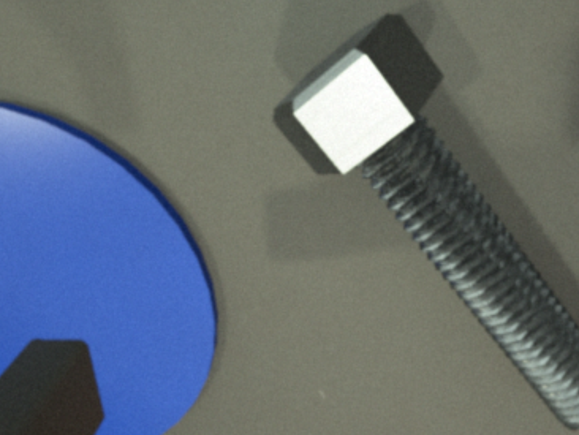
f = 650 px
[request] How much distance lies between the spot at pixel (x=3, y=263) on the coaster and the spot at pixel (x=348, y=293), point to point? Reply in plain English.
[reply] Straight-line distance, the spot at pixel (x=3, y=263) on the coaster to the spot at pixel (x=348, y=293): 77 mm.
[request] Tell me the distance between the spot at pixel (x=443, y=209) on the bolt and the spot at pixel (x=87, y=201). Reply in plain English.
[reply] The straight-line distance between the spot at pixel (x=443, y=209) on the bolt and the spot at pixel (x=87, y=201) is 74 mm.
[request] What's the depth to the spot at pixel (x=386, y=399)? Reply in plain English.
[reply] The spot at pixel (x=386, y=399) is at a depth of 157 mm.
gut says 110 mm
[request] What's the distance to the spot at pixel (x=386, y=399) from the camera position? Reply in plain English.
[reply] The distance from the camera to the spot at pixel (x=386, y=399) is 157 mm.
